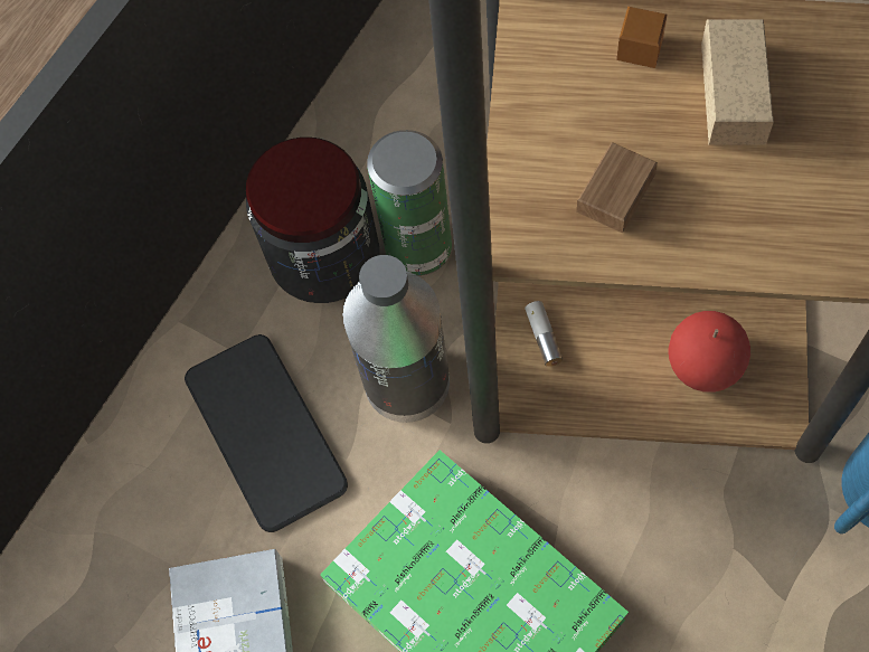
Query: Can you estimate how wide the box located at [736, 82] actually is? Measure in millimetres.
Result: 37
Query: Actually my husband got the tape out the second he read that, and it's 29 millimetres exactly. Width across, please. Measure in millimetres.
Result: 29
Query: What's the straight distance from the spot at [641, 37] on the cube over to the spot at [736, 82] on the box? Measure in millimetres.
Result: 49
